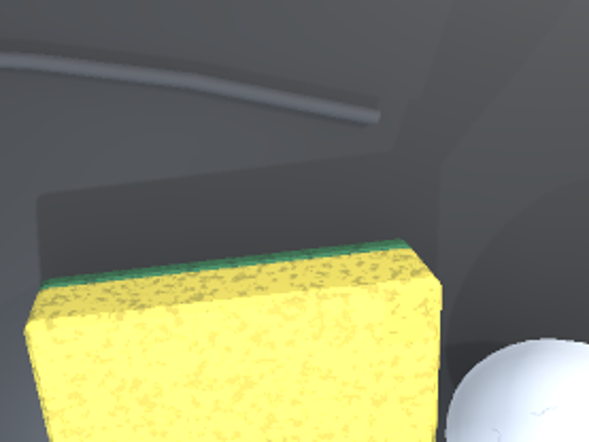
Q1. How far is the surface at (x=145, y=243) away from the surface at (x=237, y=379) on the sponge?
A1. 48 millimetres

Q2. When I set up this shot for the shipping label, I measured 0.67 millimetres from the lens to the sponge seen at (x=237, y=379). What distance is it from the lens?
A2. About 192 millimetres, going by the photo. Is 0.67 millimetres a typo?

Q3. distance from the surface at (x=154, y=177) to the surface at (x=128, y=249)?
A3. 24 millimetres

